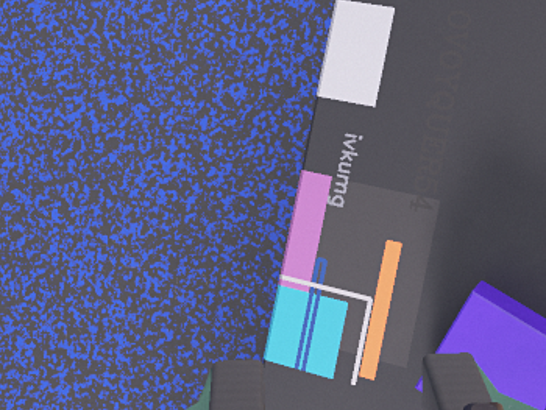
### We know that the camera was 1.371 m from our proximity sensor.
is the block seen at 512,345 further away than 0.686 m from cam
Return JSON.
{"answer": false}

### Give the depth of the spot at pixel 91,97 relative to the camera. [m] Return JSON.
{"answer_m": 1.379}

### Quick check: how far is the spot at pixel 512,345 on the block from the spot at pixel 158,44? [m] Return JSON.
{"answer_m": 0.997}

